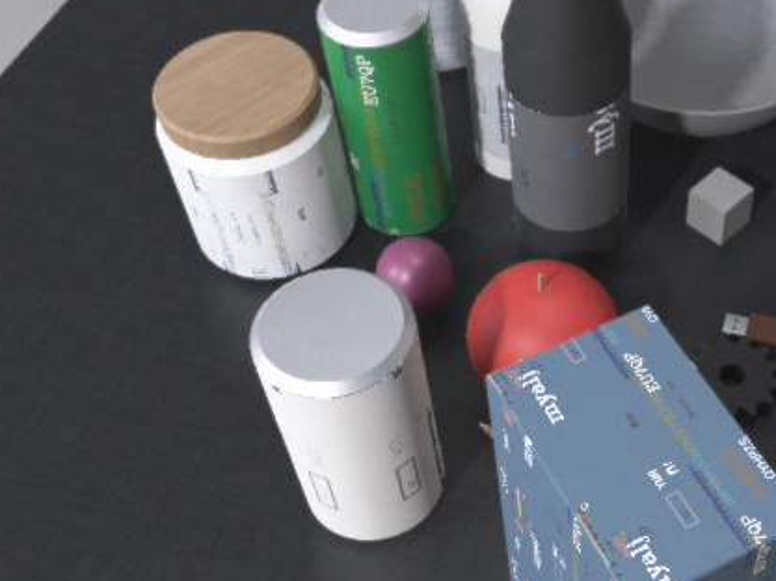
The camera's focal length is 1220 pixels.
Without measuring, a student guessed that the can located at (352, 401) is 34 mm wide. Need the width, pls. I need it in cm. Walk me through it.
Distance from the camera ≈ 50.1 cm
Edges: (282, 428), (425, 380)
Size in pixels = √((425 − 282)² + (428 − 380)²) = 151 px
True size = distance from the camera × size in pixels / focal length = 50.1 × 151 / 1220 = 6.2 cm
